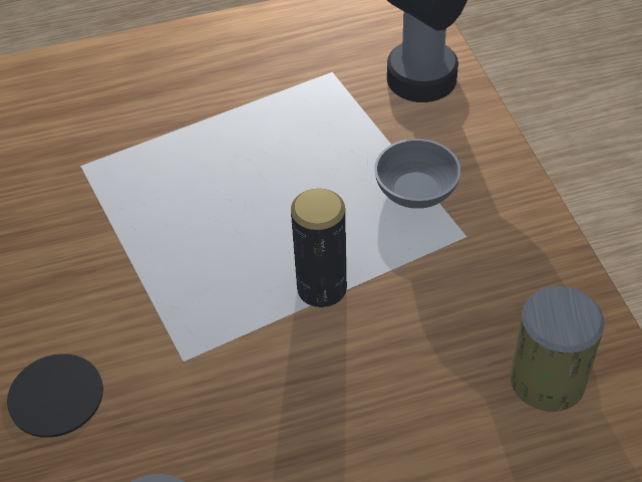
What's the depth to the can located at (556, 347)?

The depth is 926 mm.

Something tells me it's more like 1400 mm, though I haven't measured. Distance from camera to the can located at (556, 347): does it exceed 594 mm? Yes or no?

Yes.

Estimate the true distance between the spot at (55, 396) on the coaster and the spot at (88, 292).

That's roughly 132 mm.

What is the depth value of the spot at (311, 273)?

Approximately 1050 mm.

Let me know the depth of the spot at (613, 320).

1074 mm or so.

